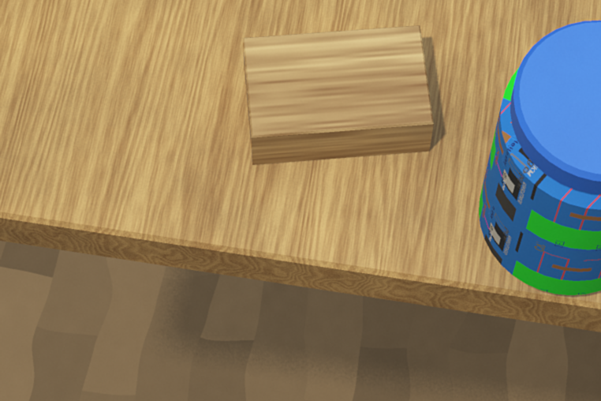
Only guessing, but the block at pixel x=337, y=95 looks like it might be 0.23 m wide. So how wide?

My estimate is 0.055 m.

